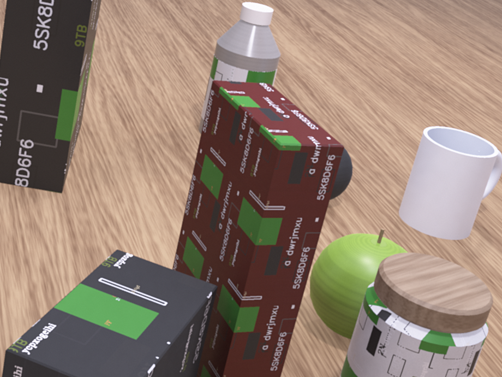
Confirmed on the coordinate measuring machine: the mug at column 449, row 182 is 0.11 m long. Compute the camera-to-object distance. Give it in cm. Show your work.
True size = 11.0 cm, as given
Edge pixels: (436, 236), (468, 132)
Size in pixels = sqrt((468 - 436)^2 + (236 - 132)^2) = 109 px
Focal length ≈ 960 px
Depth = focal length * true size / size in pixels = 960 * 11.0 / 109 = 96.9 cm
